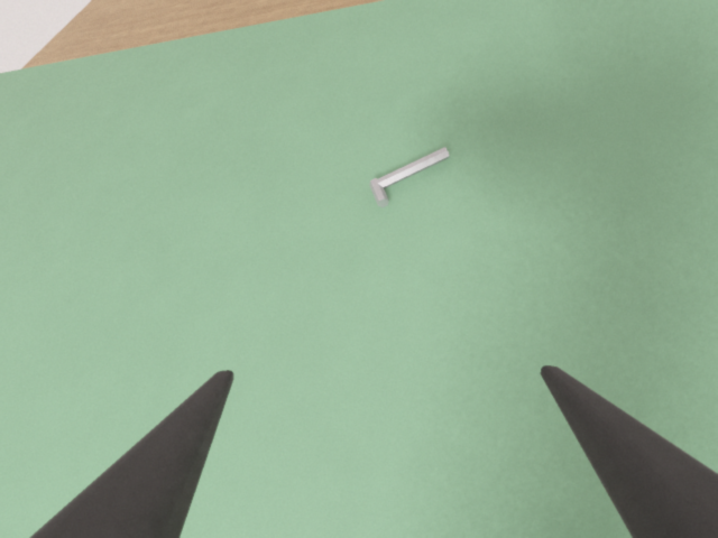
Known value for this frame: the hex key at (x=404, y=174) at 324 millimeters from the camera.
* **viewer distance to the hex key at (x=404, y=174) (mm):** 324
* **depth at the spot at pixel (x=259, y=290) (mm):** 318
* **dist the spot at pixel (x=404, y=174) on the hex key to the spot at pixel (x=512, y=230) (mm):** 85
